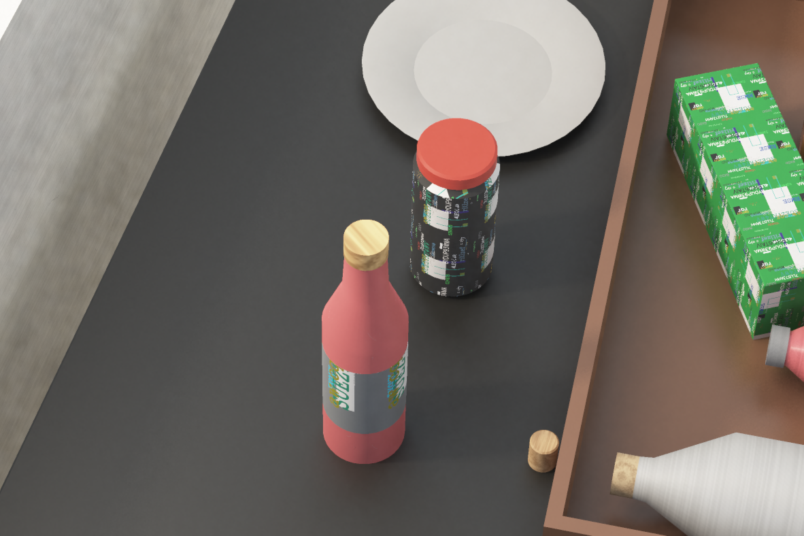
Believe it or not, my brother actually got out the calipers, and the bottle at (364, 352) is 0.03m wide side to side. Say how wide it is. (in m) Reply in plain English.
Edge to edge, the bottle at (364, 352) spans 0.03m.
